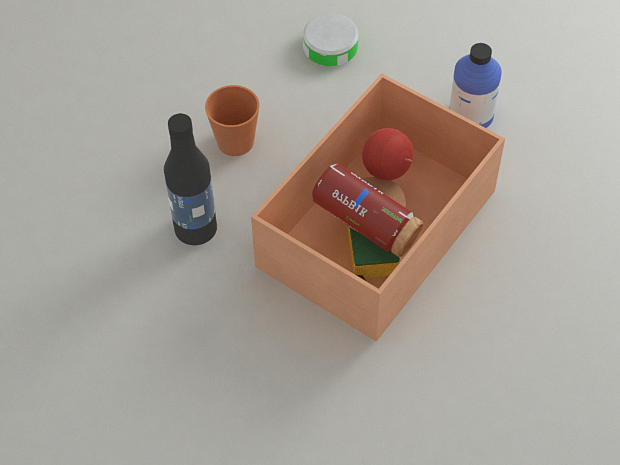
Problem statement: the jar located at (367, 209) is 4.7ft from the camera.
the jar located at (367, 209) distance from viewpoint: 4.7ft
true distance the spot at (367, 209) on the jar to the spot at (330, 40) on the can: 1.1ft
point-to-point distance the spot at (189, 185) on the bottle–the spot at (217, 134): 0.5ft
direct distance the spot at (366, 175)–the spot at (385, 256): 0.5ft
